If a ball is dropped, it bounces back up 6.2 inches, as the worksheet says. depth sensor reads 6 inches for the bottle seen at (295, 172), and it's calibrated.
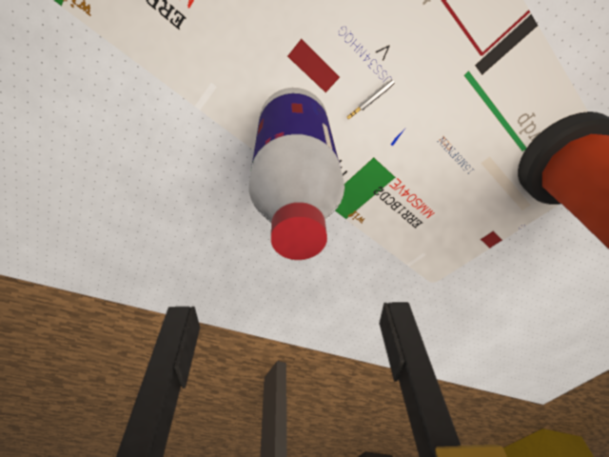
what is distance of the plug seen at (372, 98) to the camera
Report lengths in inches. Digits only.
9
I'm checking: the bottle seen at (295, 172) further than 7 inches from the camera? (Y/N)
N
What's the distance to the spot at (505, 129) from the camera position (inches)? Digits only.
10
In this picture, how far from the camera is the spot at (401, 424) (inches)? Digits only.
71
